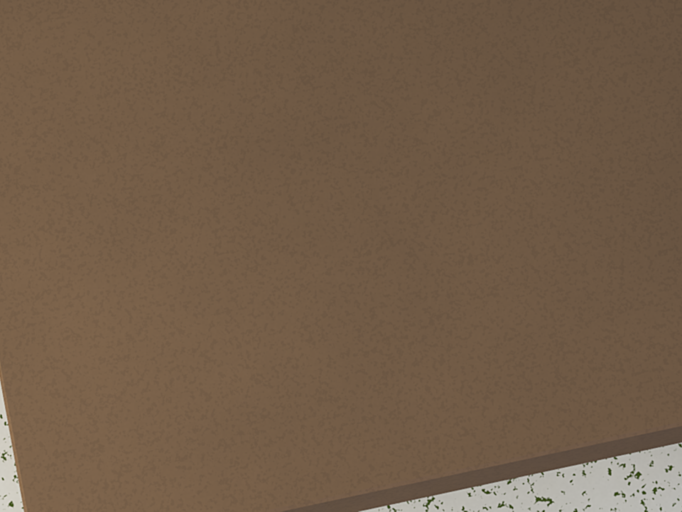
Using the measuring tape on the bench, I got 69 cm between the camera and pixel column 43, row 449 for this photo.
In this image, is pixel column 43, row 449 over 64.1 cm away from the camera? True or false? true
